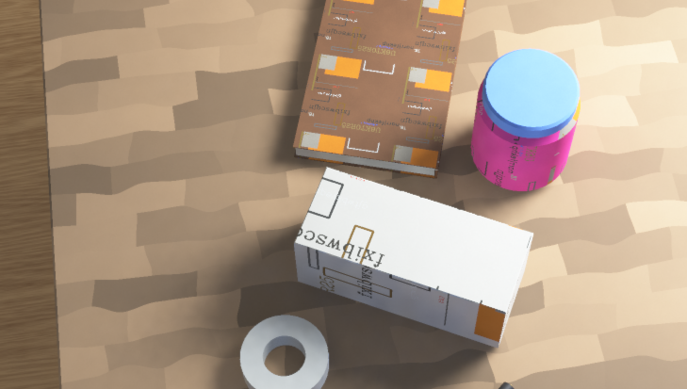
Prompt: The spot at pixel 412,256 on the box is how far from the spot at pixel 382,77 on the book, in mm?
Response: 195 millimeters

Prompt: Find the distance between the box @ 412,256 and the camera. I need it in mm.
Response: 1009 millimeters

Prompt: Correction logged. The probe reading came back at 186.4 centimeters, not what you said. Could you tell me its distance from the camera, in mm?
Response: 1864 millimeters

